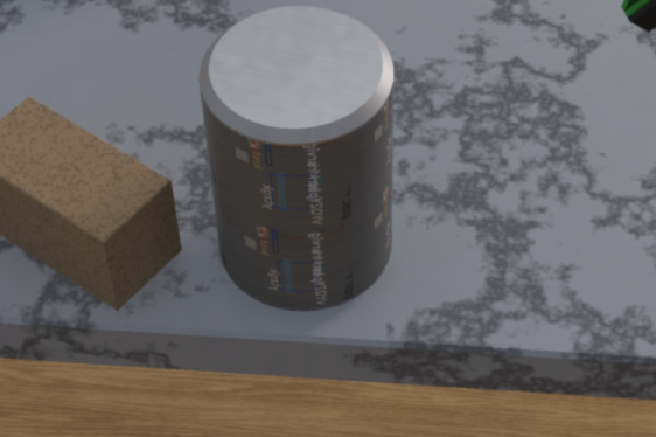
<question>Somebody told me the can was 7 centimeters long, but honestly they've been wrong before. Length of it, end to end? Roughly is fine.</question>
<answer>13 centimeters</answer>
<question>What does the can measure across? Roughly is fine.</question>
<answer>7 centimeters</answer>
